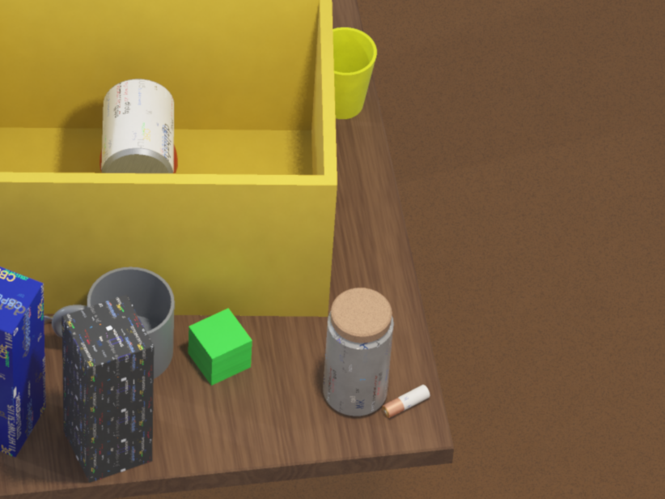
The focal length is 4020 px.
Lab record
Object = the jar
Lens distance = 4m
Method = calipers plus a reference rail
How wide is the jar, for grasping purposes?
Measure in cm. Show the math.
Distance from the camera: about 400.0 cm (from the question)
Edge pixels: (326, 348), (390, 354)
Span in pixels = sqrt((390 - 326)^2 + (354 - 348)^2) = 64 px
Actual span = distance from the camera * span in pixels / focal length = 400.0 * 64 / 4020 = 6.4 cm
